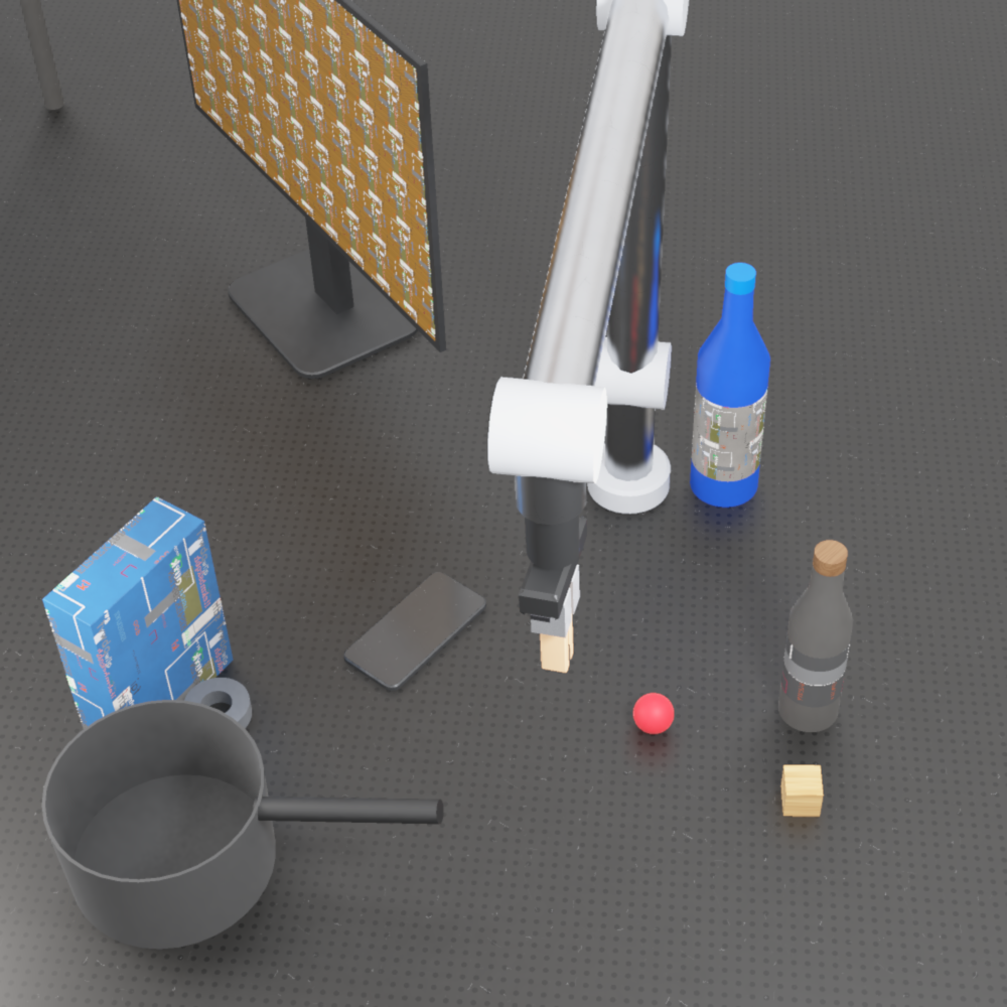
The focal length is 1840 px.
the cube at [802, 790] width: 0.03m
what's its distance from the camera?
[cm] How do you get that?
Actual span: about 3.0 cm (from the question)
Edge pixels: (781, 790), (822, 790)
Span in the image = 822 - 781 = 41 px
Depth = focal length * actual span / span in the image = 1840 * 3.0 / 41 = 134.6 cm
